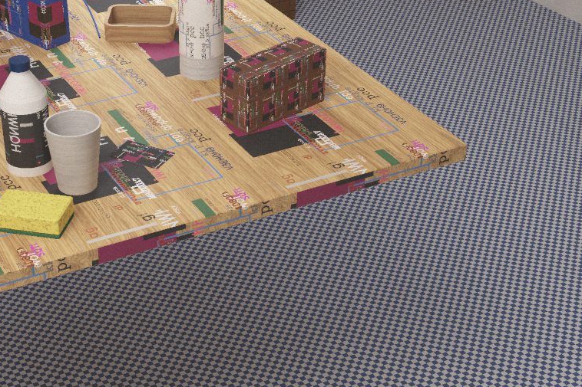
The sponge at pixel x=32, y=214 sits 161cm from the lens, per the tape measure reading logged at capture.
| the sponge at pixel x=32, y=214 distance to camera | 161cm |
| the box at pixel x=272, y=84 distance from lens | 184cm |
